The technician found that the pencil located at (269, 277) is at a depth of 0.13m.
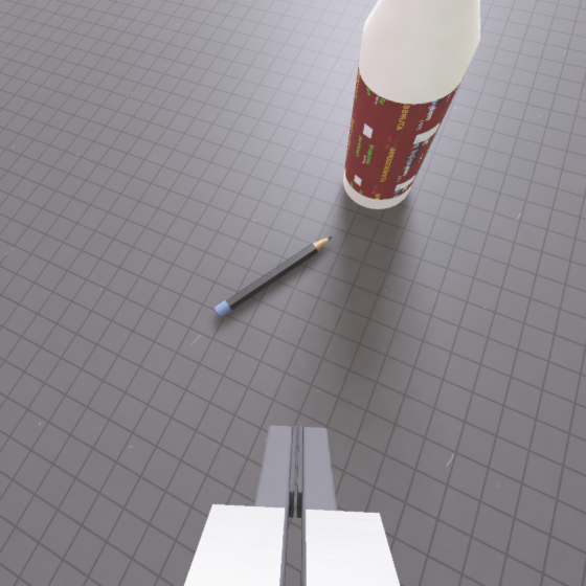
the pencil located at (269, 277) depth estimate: 0.13m
